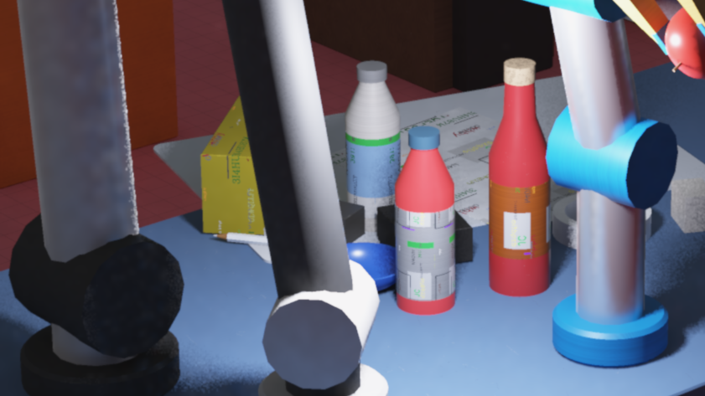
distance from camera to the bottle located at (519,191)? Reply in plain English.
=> I'd say 10.2 ft.
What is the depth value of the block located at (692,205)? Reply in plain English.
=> Roughly 10.8 ft from the viewpoint.
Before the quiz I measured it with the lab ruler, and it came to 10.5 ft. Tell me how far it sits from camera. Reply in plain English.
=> It's 10.5 ft.
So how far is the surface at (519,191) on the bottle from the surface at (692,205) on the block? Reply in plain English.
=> Straight line: 0.8 ft.
